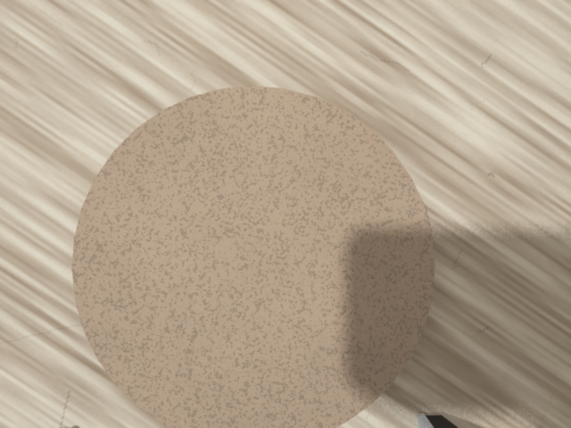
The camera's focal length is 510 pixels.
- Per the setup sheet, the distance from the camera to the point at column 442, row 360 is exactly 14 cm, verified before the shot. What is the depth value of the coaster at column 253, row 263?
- The depth is 13.5 cm.
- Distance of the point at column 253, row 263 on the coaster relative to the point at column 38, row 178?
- 6.2 cm
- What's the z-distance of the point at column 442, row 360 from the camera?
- That's 14 cm.
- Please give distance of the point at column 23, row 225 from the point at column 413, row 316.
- 10.7 cm
